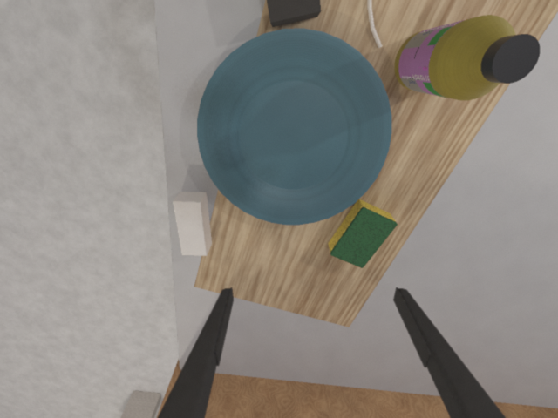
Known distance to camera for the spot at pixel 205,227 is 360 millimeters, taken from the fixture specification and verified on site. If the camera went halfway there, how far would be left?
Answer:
That comes to 180 millimeters.
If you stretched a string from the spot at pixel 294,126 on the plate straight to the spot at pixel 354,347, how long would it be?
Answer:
Straight line: 400 millimeters.
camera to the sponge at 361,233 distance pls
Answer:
350 millimeters.
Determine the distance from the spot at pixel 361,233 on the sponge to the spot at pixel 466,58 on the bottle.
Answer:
I get 211 millimeters.
